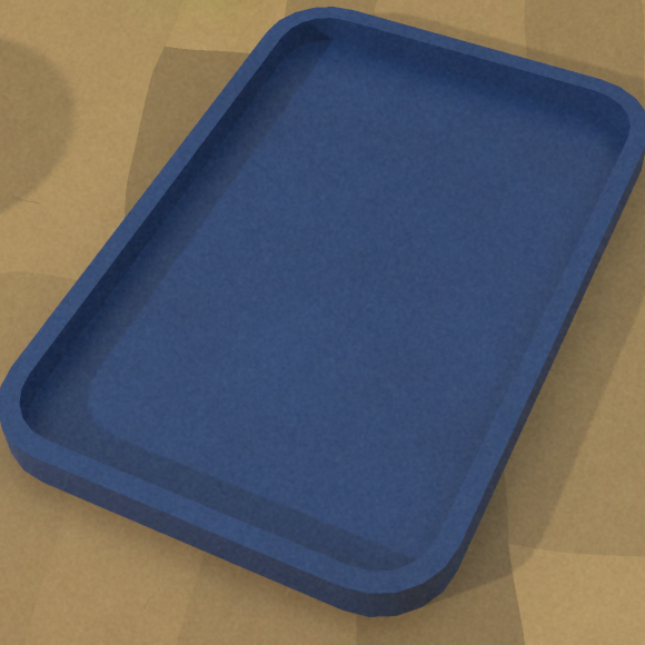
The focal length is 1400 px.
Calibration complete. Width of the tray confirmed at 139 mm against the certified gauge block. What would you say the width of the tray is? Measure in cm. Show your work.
Physical size = 13.9 cm (from the question)
Answer: 13.9 cm
